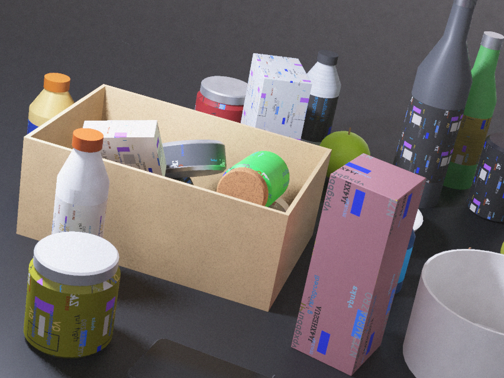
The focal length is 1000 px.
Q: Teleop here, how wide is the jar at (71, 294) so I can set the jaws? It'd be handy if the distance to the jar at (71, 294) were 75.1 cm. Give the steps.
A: Distance from the camera ~ 93.5 cm
Edge pixels: (27, 289), (116, 300)
Size in the image = sqrt((116 - 27)**2 + (300 - 289)**2) = 90 px
Real size = distance from the camera * size in the image / focal length = 93.5 * 90 / 1000 = 8.4 cm
